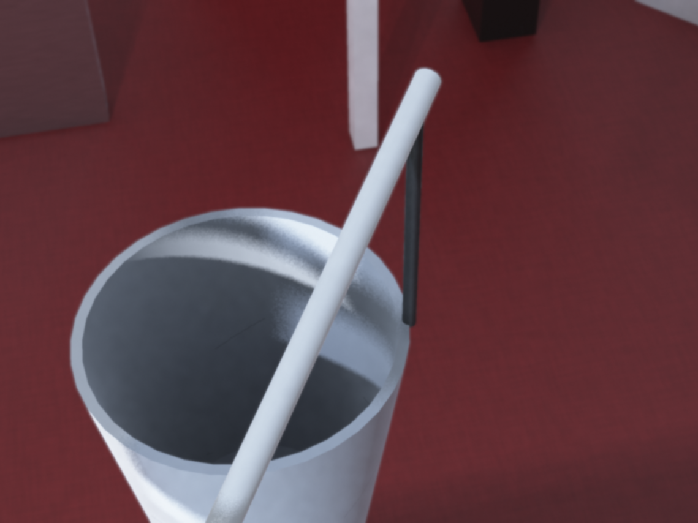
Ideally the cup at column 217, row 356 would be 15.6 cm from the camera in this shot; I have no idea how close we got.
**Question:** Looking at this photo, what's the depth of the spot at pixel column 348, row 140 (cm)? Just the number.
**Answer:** 208.9

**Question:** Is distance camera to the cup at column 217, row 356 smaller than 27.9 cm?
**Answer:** Nope

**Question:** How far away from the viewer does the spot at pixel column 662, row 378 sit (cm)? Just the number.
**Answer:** 176.4

